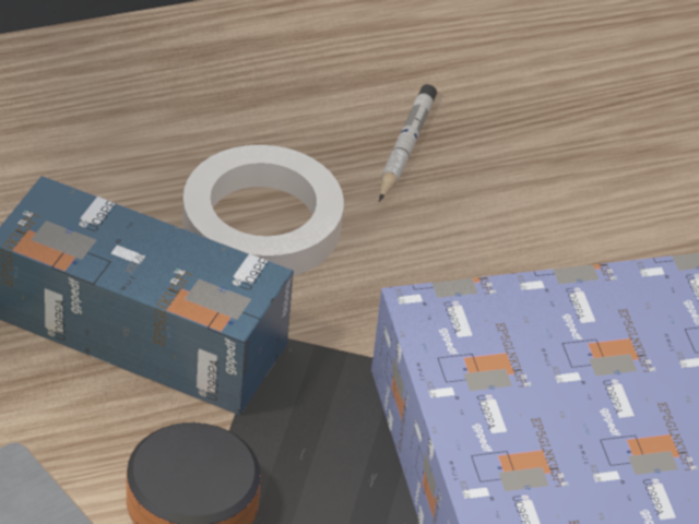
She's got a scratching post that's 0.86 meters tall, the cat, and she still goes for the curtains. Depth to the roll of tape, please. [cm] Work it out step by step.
Actual size ~ 11.7 cm
Opposite edges: (194, 170), (339, 232)
Apparent size = sqrt((339 - 194)**2 + (232 - 170)**2) = 158 px
Focal length ~ 2490 px
Depth = focal length * actual size / apparent size = 2490 * 11.7 / 158 = 184.4 cm
